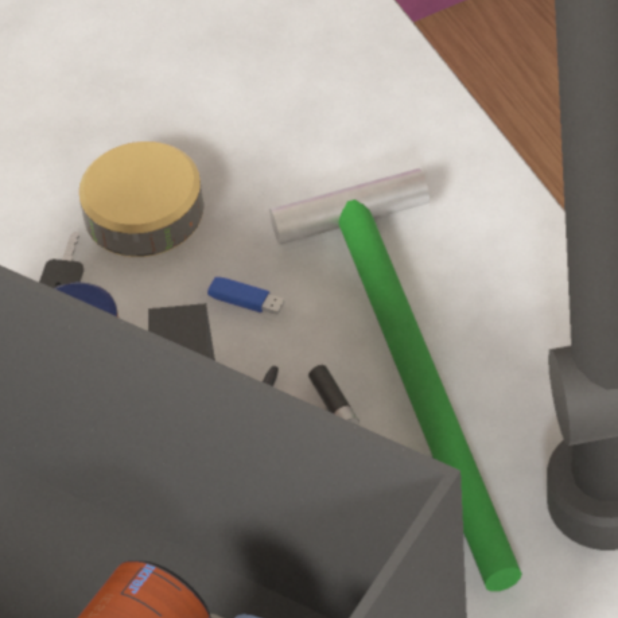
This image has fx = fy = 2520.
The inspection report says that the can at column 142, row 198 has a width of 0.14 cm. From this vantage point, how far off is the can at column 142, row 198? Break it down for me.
0.14 cm can't be right, so I'll go by the picture.
Real size ~ 8.4 cm
Opposite edges: (81, 209), (200, 189)
Size in pixels = sqrt((200 - 81)**2 + (209 - 189)**2) = 121 px
Distance = focal length * real size / size in pixels = 2520 * 8.4 / 121 = 174.9 cm
